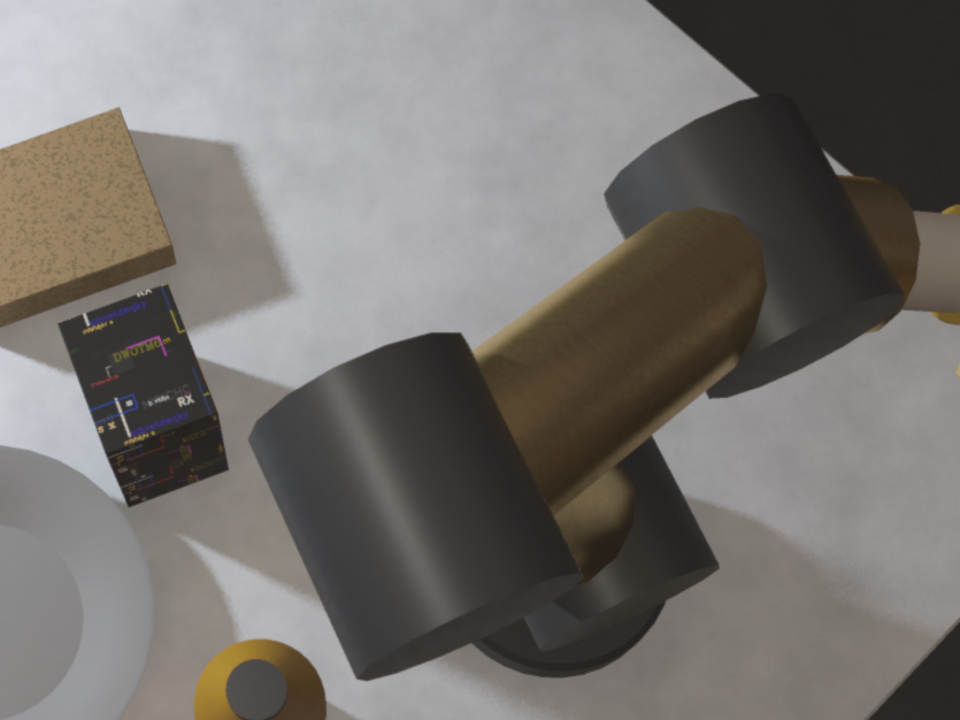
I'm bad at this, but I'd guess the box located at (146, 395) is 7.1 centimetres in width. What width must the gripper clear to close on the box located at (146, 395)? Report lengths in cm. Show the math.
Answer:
Depth: about 103.4 cm
Edge pixels: (91, 416), (202, 375)
Span in pixels = sqrt((202 - 91)^2 + (416 - 375)^2) = 118 px
Focal length: about 1880 px
Actual span = depth * span in pixels / focal length = 103.4 * 118 / 1880 = 6.5 cm
